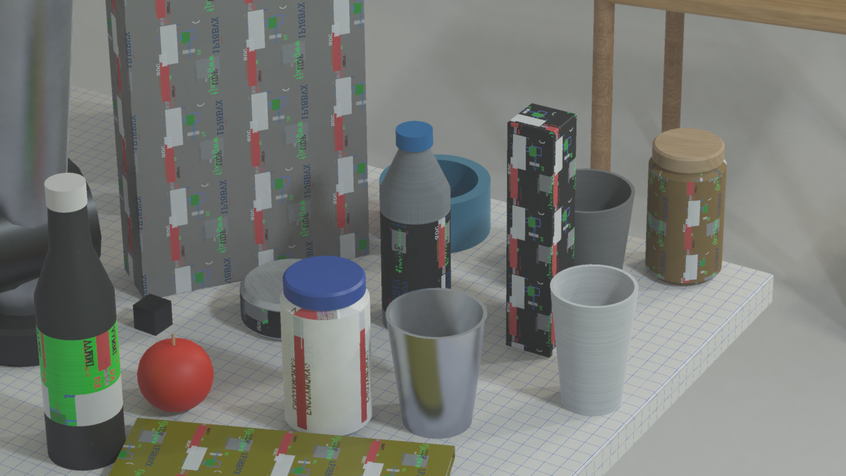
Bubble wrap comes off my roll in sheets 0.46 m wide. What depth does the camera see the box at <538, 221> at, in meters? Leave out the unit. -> 2.13
